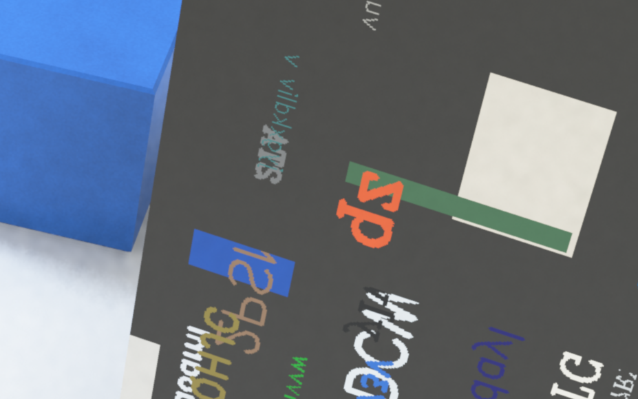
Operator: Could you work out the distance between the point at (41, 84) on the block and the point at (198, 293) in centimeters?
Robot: about 12 cm
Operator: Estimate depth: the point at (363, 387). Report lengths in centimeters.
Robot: about 37.9 cm
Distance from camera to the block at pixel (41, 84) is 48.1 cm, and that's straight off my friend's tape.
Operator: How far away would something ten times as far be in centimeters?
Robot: 481 cm
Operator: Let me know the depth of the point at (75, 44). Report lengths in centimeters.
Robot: about 48.8 cm
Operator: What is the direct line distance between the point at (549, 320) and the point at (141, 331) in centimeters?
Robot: about 8 cm
